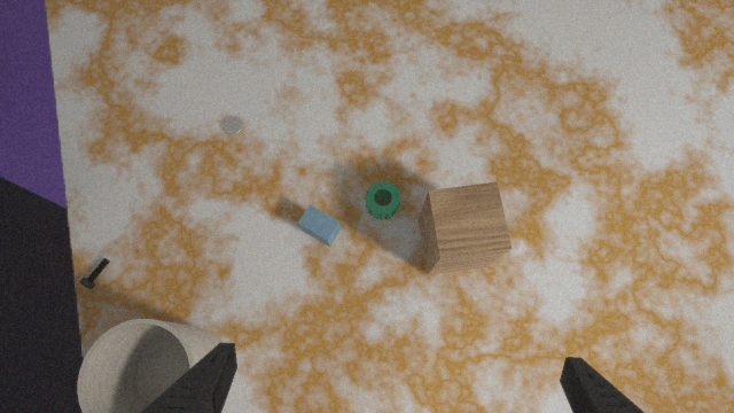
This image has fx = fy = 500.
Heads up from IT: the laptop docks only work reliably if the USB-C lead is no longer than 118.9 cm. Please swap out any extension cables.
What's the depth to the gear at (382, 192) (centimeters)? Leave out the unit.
43.4
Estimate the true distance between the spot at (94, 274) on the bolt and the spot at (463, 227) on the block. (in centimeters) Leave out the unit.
30.4
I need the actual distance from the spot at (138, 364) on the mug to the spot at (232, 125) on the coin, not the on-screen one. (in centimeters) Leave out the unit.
21.7
